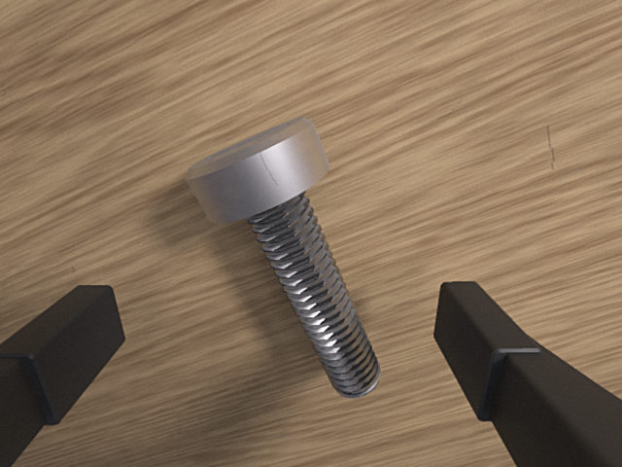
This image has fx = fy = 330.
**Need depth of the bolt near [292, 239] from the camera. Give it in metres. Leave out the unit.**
0.09

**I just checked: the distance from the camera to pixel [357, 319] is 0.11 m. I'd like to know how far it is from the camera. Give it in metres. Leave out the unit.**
0.11

